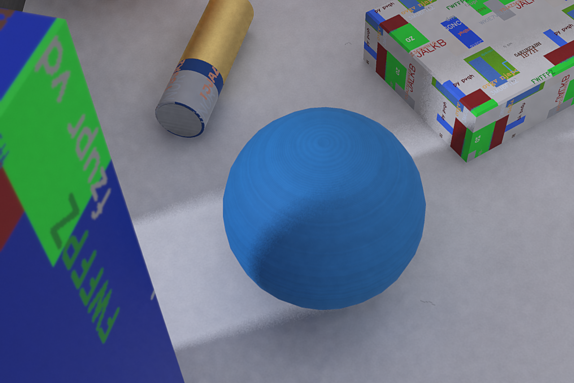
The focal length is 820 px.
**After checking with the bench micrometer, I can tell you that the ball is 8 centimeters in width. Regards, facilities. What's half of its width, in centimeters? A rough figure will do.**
4 centimeters

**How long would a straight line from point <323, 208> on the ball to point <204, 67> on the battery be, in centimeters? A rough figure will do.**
Approx. 15 centimeters

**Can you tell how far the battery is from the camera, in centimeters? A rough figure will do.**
Approx. 42 centimeters

